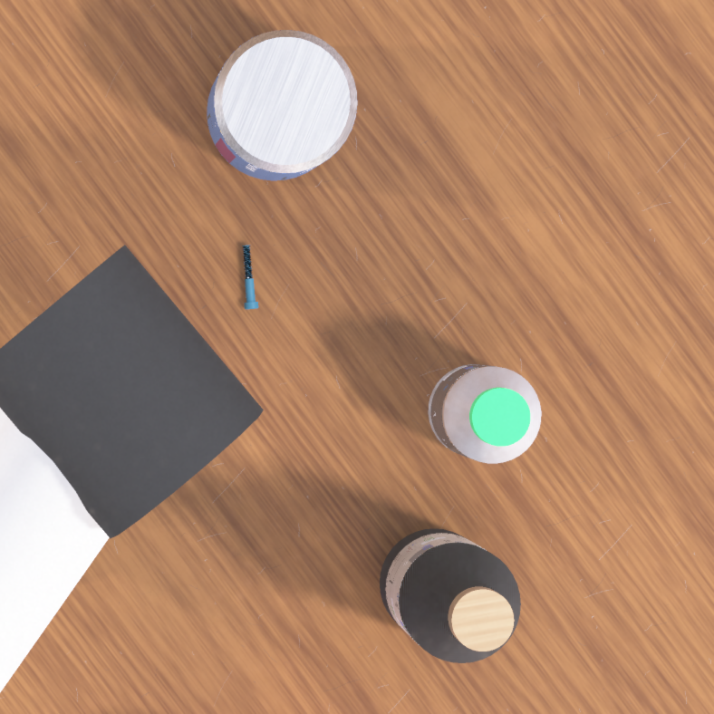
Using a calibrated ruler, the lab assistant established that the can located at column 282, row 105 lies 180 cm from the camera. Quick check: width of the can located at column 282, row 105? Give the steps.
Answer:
Distance from the camera = 180.0 cm (your figure)
Edge pixels: (218, 74), (346, 138)
Apparent span = sqrt((346 - 218)^2 + (138 - 74)^2) = 143 px
Focal length: about 3490 px
Physical span = distance from the camera * apparent span / focal length = 180.0 * 143 / 3490 = 7.4 cm
